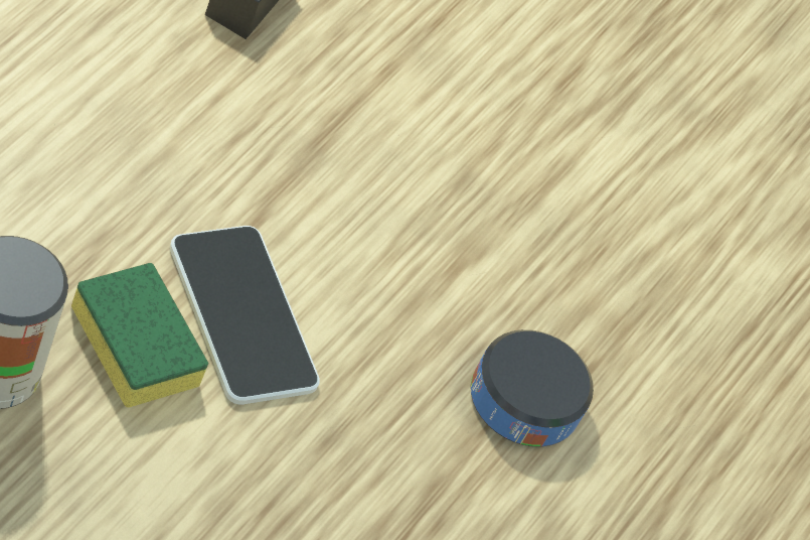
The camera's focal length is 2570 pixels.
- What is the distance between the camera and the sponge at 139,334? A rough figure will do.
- 1.8 m.
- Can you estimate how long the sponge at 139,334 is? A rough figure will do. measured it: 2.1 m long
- 2.1 m can't be right. It looks like about 0.1 m.
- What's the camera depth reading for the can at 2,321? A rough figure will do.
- 1.7 m.
